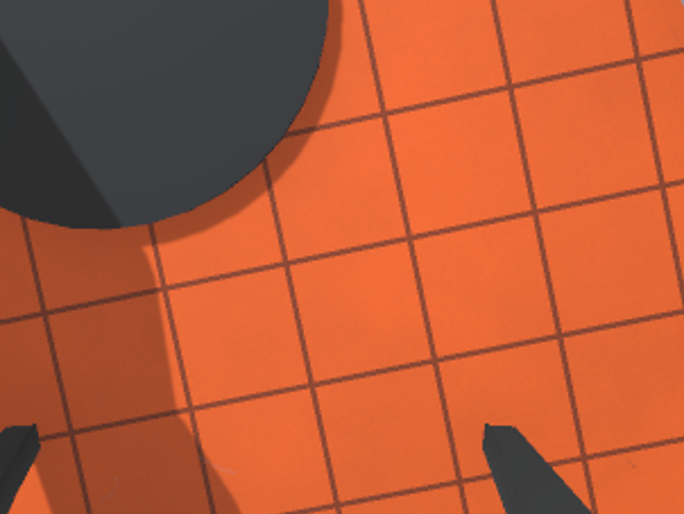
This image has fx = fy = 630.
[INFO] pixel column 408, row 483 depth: 15.2 centimeters
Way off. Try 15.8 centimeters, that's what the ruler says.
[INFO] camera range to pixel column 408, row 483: 15.8 centimeters
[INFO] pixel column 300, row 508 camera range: 15.8 centimeters
